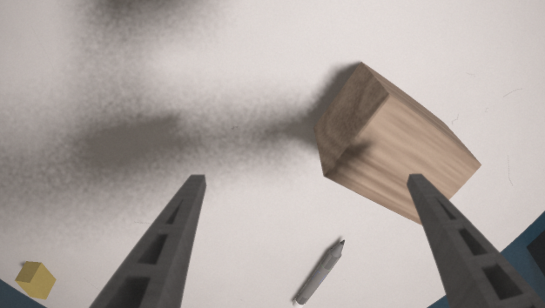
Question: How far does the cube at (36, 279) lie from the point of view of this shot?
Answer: It's 9.7 inches away.

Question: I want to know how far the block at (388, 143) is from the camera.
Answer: Looks like 4.9 inches.

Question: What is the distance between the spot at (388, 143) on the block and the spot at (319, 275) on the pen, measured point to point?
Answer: About 5.7 inches, straight-line.

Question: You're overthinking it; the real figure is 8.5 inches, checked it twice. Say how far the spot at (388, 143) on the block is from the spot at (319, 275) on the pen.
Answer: It's 8.5 inches, as stated.

